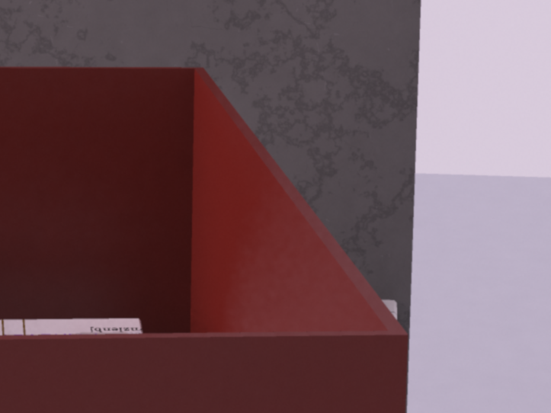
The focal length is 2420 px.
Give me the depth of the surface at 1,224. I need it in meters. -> 1.33m.
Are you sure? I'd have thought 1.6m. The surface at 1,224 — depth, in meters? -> 1.33m.
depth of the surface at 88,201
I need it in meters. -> 1.34m.
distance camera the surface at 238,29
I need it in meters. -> 1.72m.
